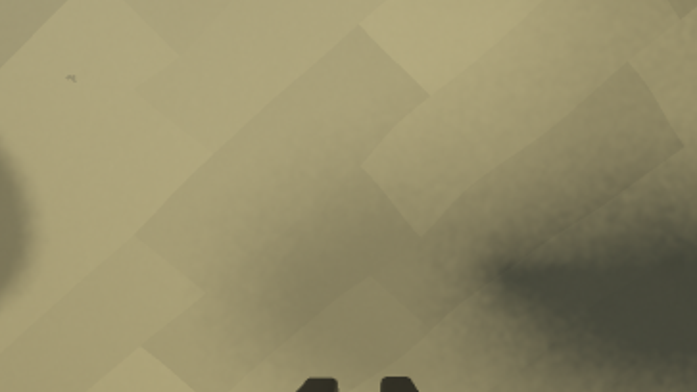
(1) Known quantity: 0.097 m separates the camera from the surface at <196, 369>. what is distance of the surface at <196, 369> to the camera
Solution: 0.097 m
